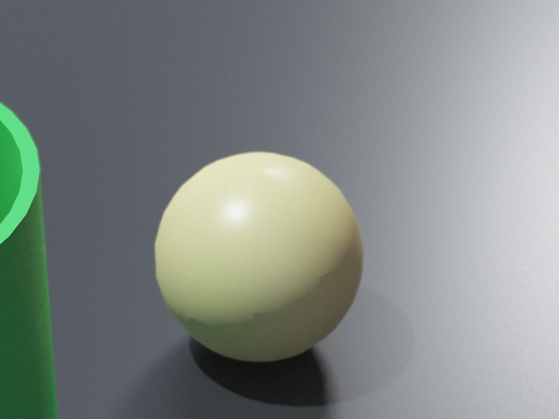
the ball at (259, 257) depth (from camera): 49.7 centimetres.
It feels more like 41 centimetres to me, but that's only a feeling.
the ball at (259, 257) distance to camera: 49.7 centimetres.
